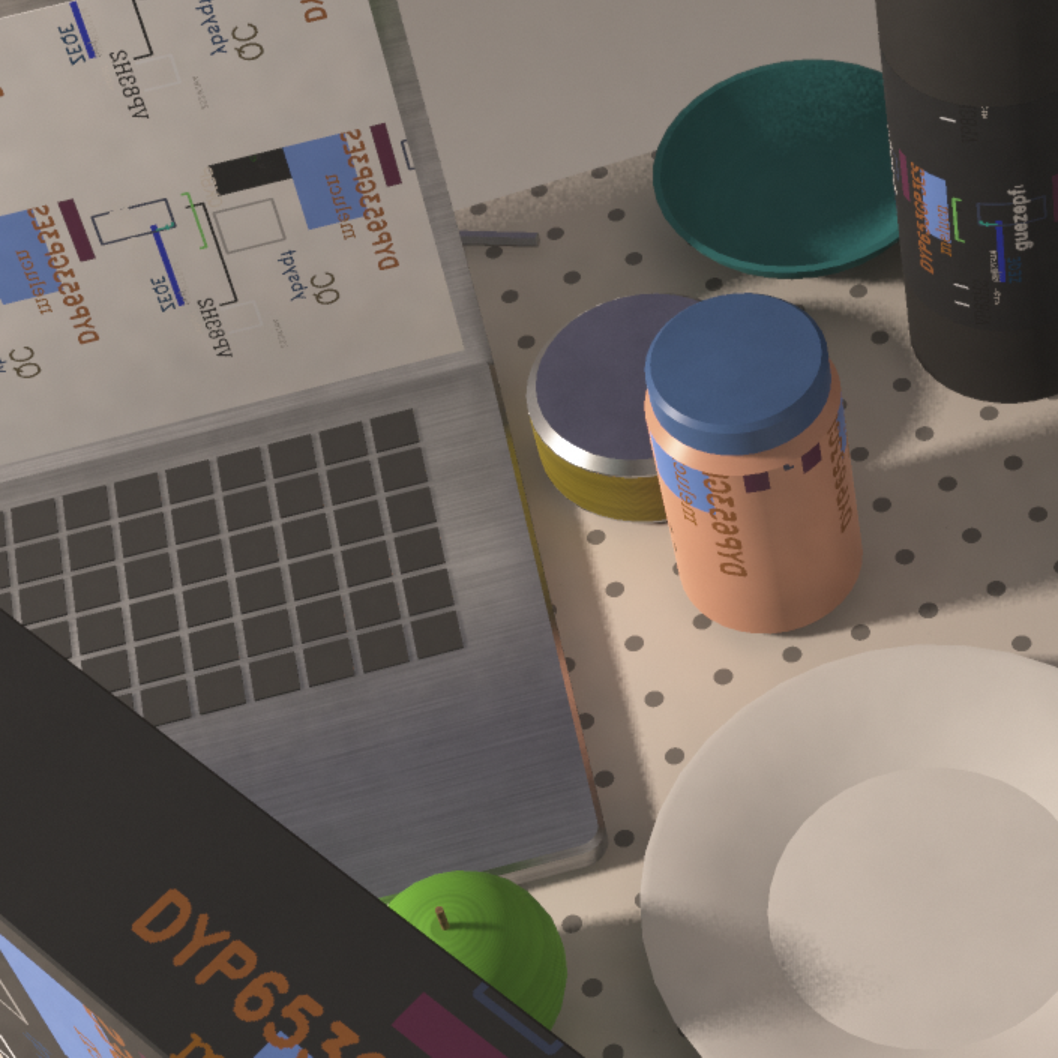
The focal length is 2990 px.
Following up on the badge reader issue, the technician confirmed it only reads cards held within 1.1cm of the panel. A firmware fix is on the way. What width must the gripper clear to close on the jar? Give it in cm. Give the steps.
Distance from the camera ~ 97.5 cm
Edge pixels: (659, 475), (848, 450)
Apparent span = sqrt((848 - 659)**2 + (475 - 450)**2) = 191 px
Physical span = distance from the camera * apparent span / focal length = 97.5 * 191 / 2990 = 6.2 cm
